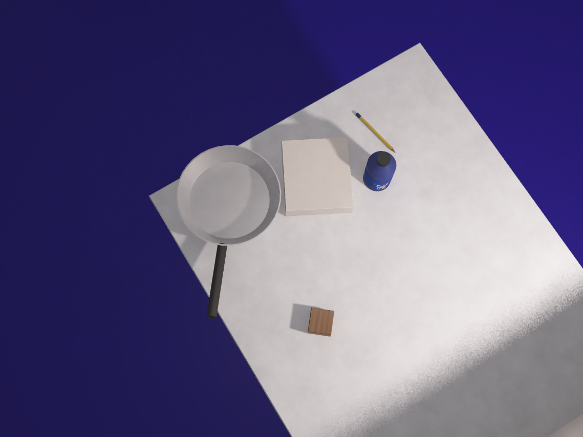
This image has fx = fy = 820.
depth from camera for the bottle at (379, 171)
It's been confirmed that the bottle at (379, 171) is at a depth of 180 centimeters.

180 centimeters.

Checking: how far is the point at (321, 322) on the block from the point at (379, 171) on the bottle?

35 centimeters.

